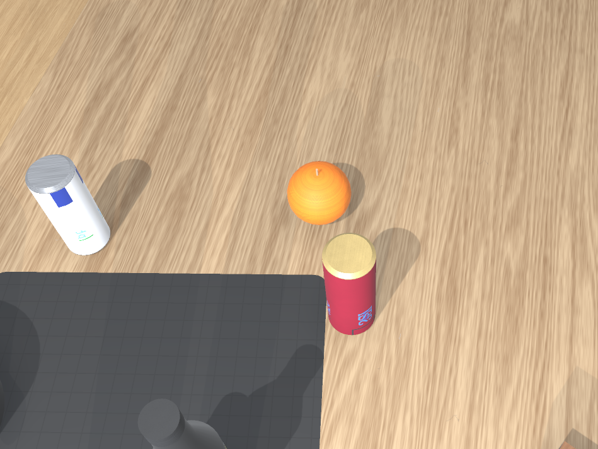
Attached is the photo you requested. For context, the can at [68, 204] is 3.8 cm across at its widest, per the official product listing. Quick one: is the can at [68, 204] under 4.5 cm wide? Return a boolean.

true

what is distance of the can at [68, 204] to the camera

56 cm from the camera.

